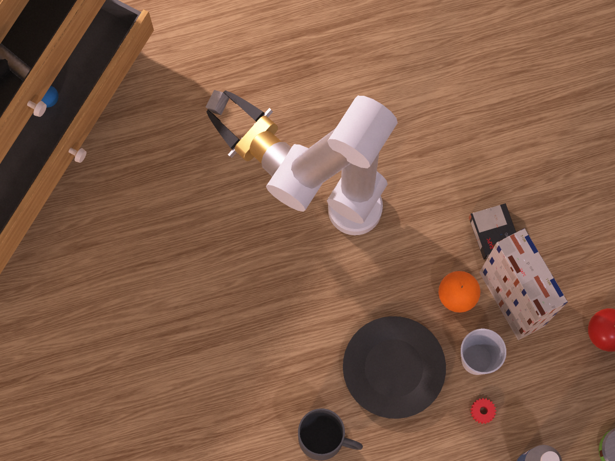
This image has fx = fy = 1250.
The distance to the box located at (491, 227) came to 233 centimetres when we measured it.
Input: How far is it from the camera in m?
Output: 2.33 m
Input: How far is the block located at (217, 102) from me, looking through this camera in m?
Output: Roughly 2.24 m
